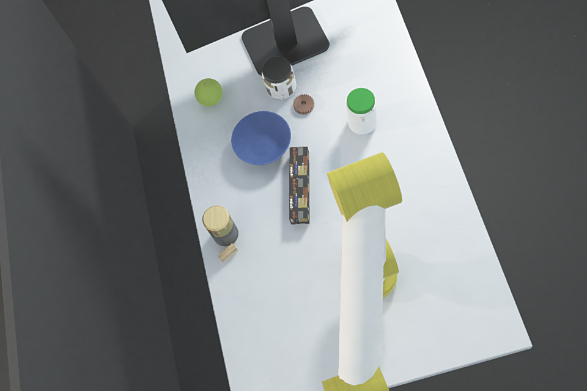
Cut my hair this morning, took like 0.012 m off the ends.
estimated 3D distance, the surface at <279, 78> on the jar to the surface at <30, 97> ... 0.7 m.
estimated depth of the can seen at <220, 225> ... 1.7 m.
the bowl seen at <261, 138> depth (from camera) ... 1.9 m.
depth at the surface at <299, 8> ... 2 m.
